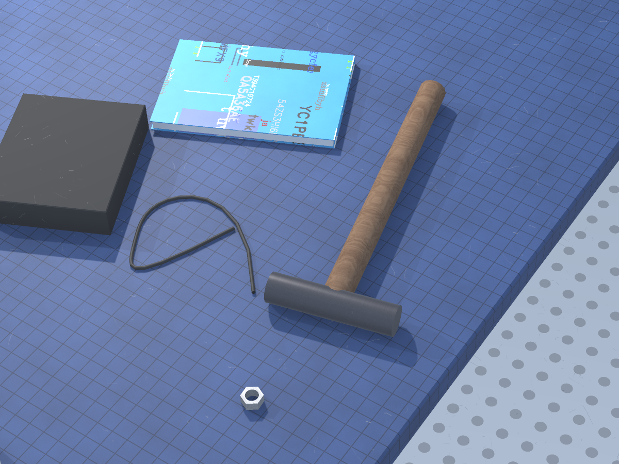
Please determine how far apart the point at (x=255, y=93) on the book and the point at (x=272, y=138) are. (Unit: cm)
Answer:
5.6 cm
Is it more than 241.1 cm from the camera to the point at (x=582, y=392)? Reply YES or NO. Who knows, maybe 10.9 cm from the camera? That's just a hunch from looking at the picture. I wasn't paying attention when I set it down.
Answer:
NO
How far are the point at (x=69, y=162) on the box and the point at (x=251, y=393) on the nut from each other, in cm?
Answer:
28.9 cm
